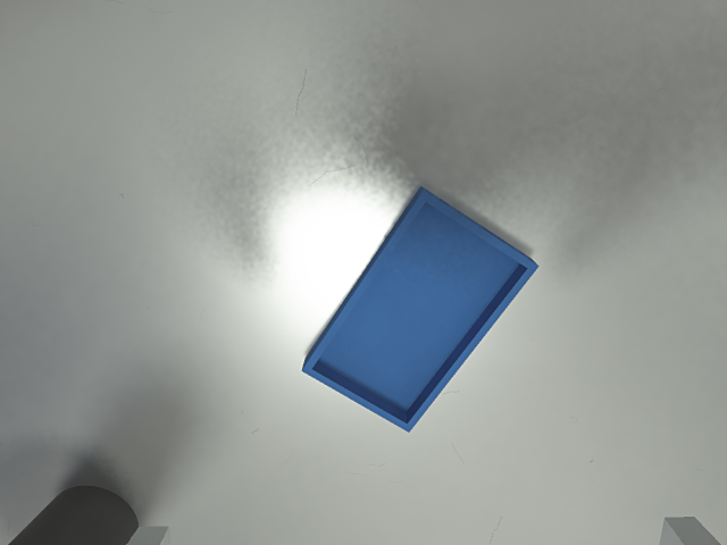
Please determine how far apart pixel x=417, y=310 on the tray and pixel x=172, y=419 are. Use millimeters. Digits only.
131
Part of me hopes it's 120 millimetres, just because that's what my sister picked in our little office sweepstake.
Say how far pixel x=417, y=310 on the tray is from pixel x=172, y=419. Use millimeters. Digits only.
131
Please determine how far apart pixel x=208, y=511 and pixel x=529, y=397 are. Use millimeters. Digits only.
173
